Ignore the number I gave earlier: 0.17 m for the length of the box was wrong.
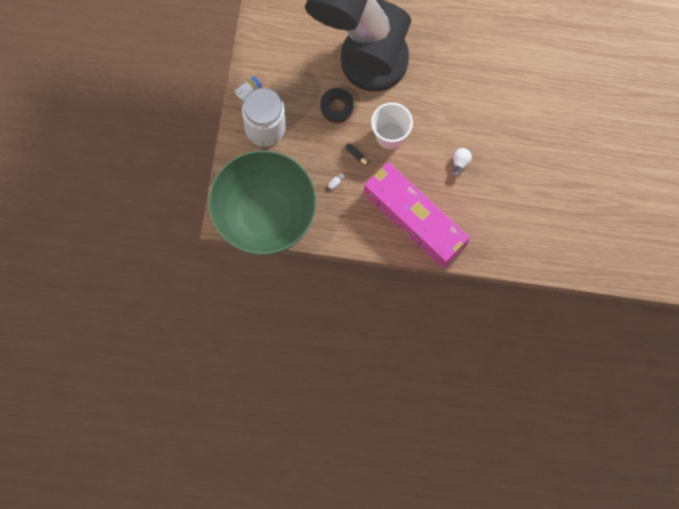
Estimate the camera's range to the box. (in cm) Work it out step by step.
True span ≈ 20.6 cm
Edge pixels: (374, 176), (456, 253)
Apparent span = sqrt((456 - 374)^2 + (253 - 176)^2) = 112 px
Focal length ≈ 1520 px
Distance = focal length * true span / apparent span = 1520 * 20.6 / 112 = 279.6 cm
